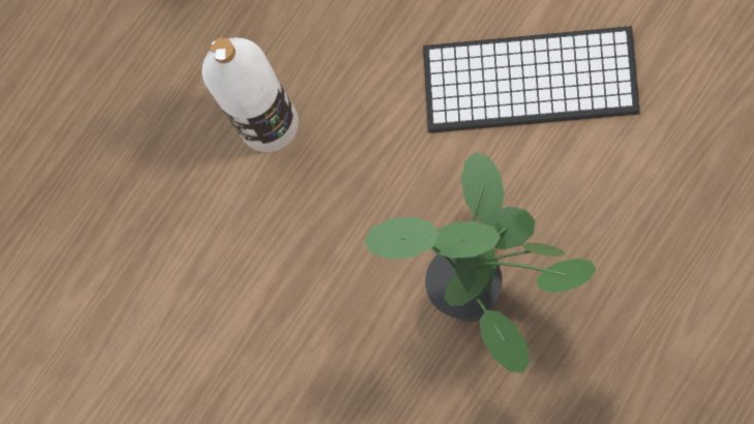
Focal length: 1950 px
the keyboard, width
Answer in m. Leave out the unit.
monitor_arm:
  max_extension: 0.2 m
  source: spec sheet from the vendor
0.13

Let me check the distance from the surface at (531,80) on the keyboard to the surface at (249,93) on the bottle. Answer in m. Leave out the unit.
0.43

